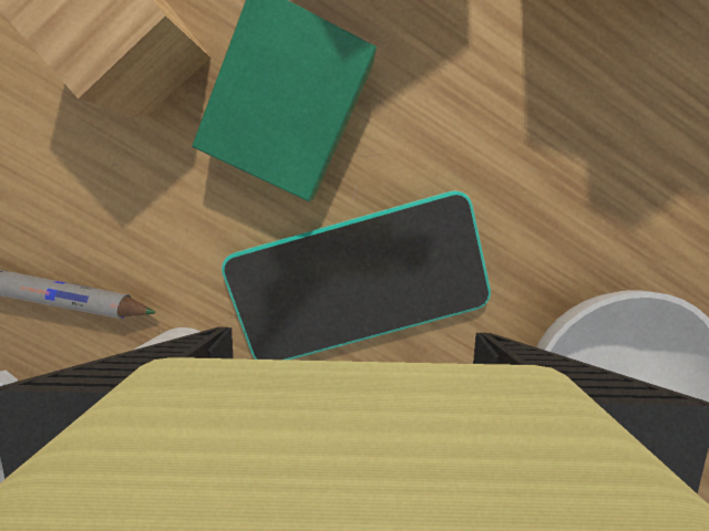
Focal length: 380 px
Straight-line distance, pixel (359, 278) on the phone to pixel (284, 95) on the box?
Roughly 103 millimetres.

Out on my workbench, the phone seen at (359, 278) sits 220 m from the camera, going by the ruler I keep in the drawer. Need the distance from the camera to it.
That 220 m doesn't fit this picture. I'd estimate 218 millimetres.

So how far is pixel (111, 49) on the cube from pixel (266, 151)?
Roughly 72 millimetres.

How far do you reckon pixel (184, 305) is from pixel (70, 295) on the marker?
Roughly 60 millimetres.

